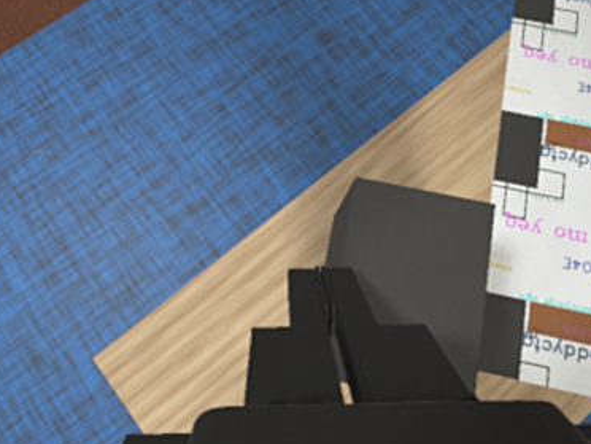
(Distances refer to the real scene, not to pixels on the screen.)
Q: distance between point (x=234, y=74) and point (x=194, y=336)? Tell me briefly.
Roughly 17.2 cm.

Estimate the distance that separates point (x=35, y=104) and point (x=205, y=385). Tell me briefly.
roughly 21.4 cm

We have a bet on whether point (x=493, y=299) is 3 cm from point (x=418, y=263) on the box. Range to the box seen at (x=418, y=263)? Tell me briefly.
Somewhere near 14.8 cm.

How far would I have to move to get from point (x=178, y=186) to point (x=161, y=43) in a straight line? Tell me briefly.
Around 10.4 cm, point to point.

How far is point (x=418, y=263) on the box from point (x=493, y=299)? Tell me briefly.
Roughly 10.1 cm.

